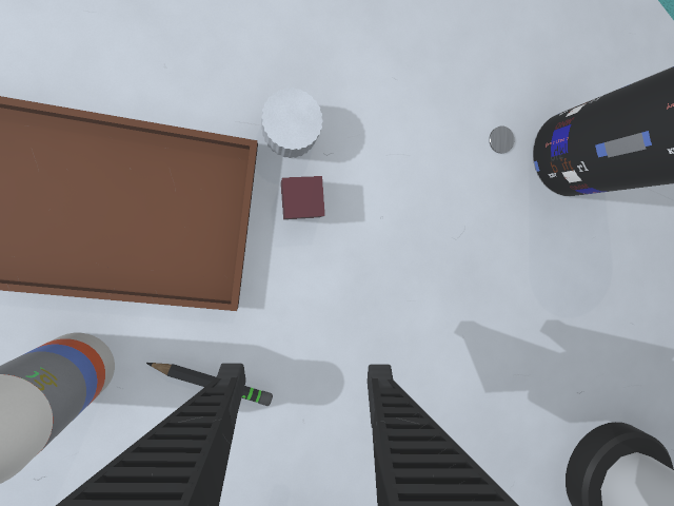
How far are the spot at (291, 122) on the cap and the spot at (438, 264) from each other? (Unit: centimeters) 14.9 centimeters
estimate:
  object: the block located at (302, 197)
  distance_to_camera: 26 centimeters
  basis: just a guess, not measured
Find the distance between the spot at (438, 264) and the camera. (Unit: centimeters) 29 centimeters
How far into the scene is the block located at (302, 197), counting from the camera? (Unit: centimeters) 24.2 centimeters
